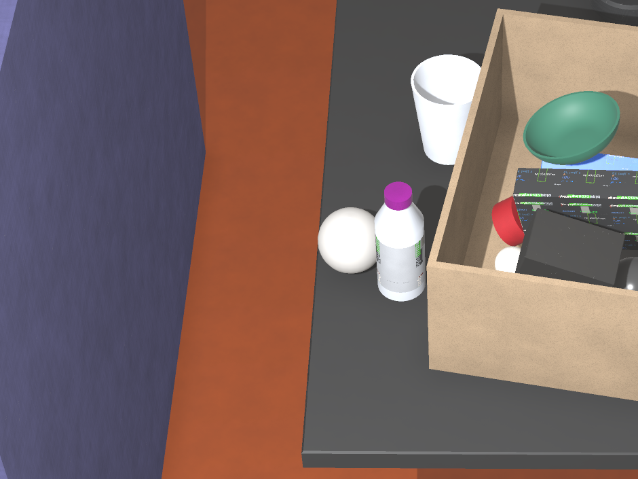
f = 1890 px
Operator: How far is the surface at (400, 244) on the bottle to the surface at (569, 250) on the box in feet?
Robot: 0.6 ft
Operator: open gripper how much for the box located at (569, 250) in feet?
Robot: 0.2 ft
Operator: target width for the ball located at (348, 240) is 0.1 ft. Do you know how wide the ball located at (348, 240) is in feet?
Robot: 0.2 ft
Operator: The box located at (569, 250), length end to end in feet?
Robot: 0.3 ft
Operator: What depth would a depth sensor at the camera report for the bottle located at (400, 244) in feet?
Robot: 6.7 ft
